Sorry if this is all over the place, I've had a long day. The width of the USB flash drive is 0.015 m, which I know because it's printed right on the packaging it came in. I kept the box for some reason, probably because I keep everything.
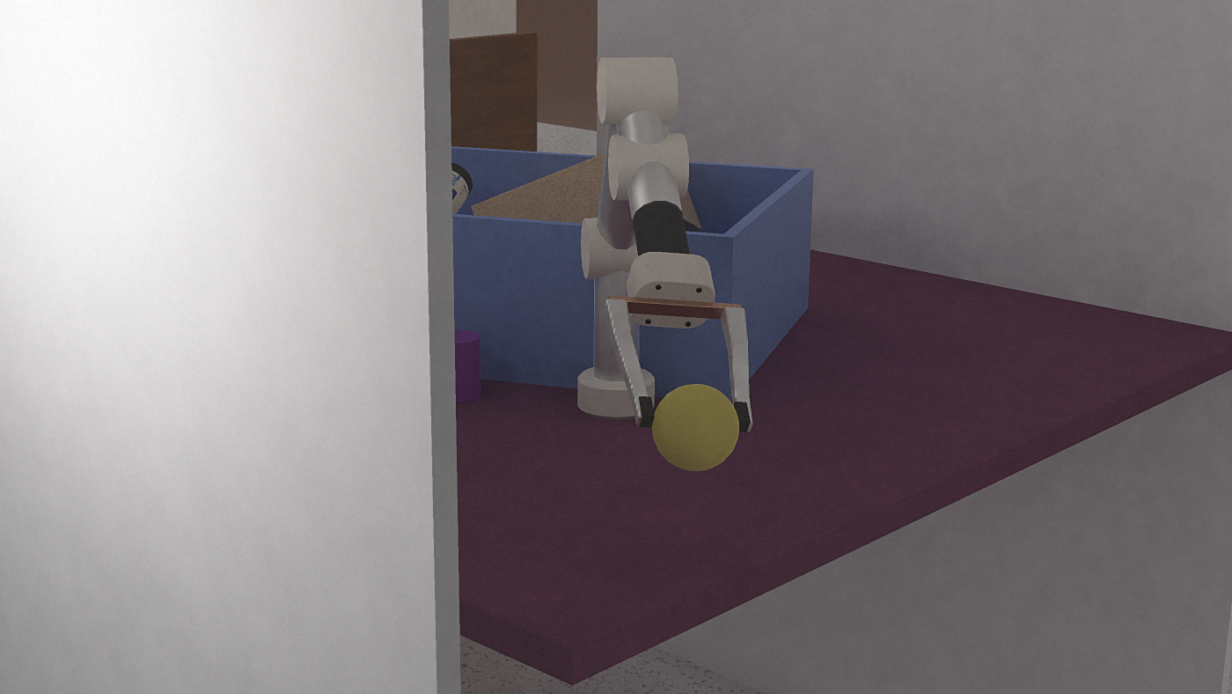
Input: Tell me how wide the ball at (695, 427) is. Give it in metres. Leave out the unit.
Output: 0.06
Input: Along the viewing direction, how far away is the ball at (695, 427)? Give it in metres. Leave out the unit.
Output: 1.29
